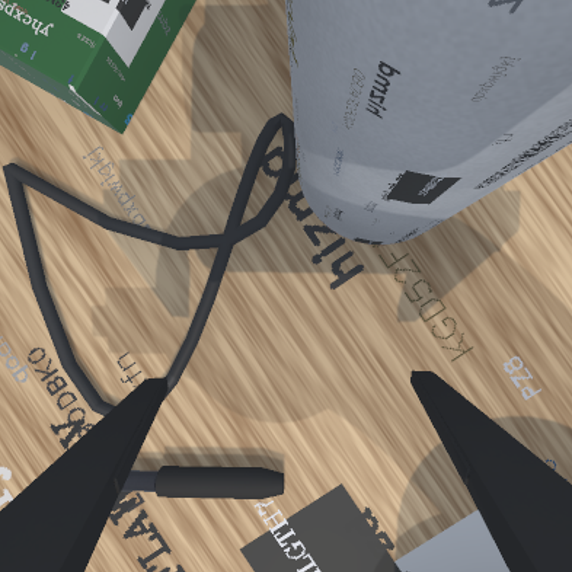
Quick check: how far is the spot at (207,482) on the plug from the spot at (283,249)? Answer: Roughly 7.9 centimeters in a straight line.
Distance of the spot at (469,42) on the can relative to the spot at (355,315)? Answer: I'd say 9.8 centimeters.
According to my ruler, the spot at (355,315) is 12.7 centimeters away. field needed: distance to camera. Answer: You said it's 12.7 centimeters.
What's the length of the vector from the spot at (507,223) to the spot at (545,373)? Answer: 5.1 centimeters
